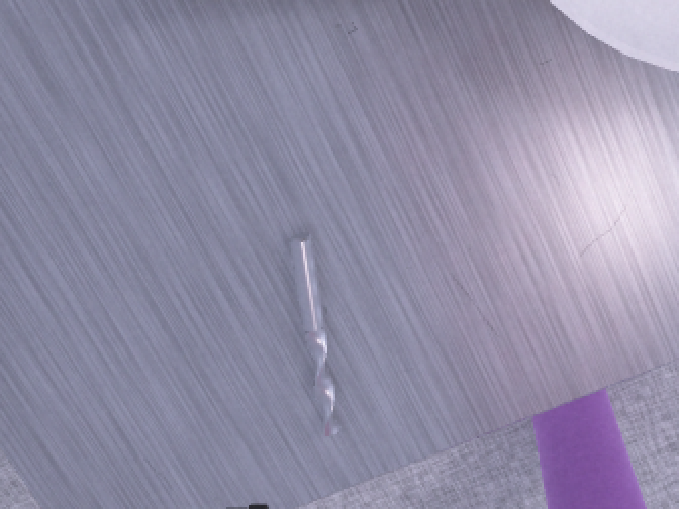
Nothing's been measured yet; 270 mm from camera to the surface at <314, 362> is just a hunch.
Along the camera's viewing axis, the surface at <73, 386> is 439 mm out.
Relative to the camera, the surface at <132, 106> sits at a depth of 392 mm.
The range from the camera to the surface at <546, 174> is 382 mm.
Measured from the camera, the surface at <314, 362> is 422 mm away.
